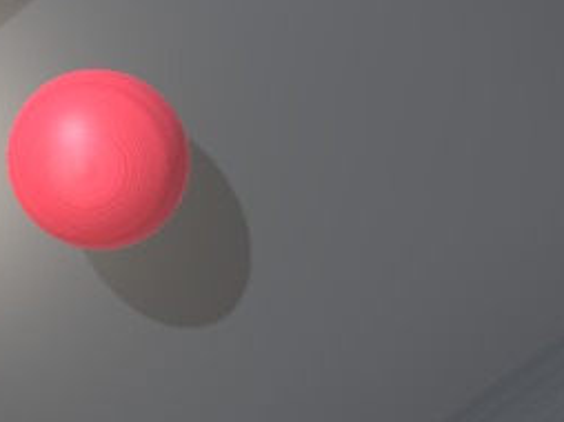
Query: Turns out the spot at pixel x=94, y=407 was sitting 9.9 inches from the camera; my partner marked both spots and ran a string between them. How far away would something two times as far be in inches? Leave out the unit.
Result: 19.8
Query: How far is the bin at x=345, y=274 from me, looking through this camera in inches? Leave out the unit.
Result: 9.7
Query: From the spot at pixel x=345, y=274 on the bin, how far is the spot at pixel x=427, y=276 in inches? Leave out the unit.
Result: 0.9
